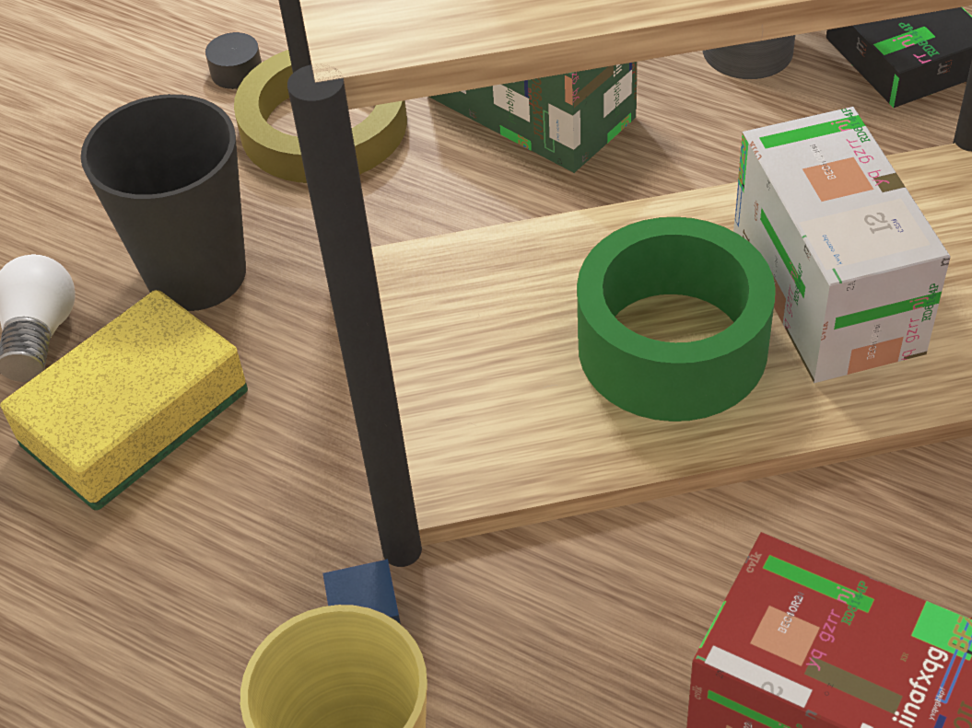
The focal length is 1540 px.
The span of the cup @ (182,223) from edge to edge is 74 millimeters.
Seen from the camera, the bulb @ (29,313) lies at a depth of 844 millimeters.
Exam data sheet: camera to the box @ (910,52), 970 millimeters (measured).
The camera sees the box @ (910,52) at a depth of 970 millimeters.
